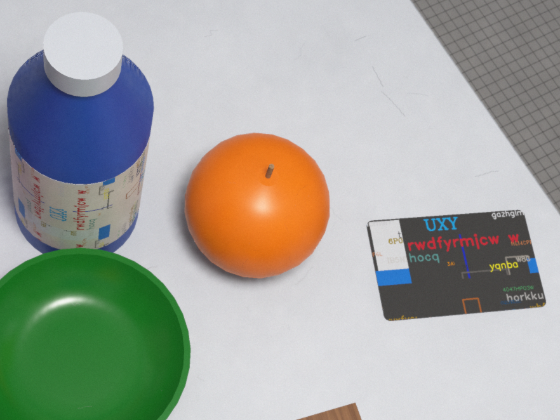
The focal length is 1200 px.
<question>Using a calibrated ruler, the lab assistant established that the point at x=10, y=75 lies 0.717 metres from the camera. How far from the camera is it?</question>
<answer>0.717 metres, as you mentioned.</answer>
